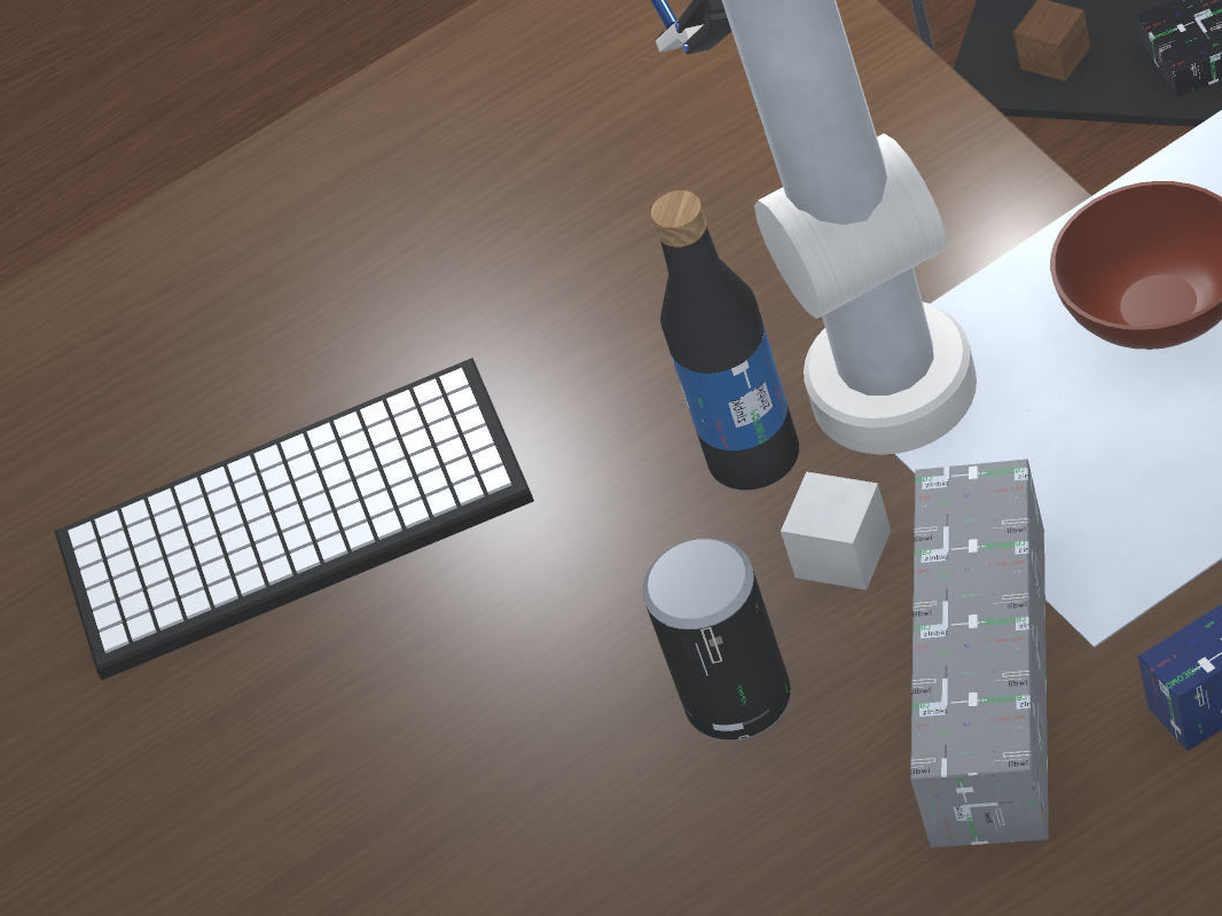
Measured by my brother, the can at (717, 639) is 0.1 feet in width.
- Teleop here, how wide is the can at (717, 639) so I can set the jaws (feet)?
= 0.1
